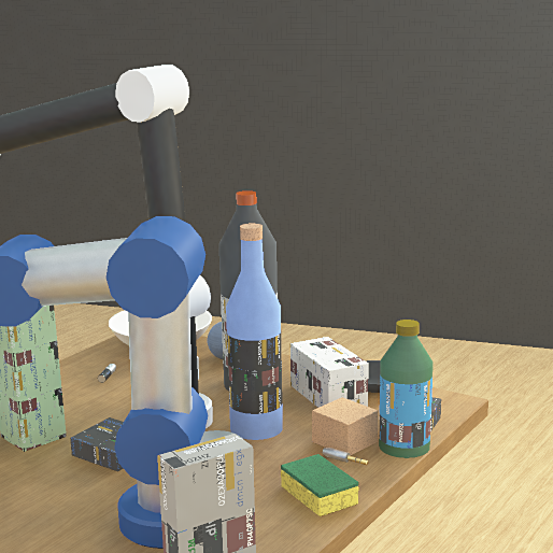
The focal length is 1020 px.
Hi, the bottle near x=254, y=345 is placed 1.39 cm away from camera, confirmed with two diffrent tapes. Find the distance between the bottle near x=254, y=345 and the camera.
1.39 cm can't be right. It looks like about 1.39m.
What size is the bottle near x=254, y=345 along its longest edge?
Around 0.31m
